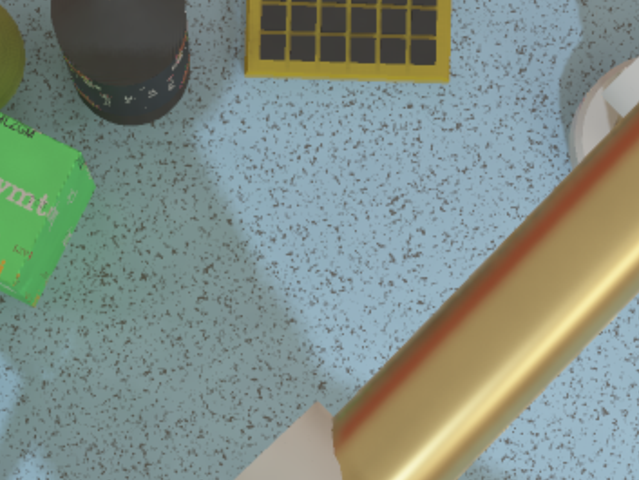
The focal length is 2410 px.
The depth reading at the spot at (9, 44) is 1.5 metres.
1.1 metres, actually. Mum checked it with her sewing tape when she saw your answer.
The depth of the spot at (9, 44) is 1.1 metres.
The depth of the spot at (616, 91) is 1 metre.
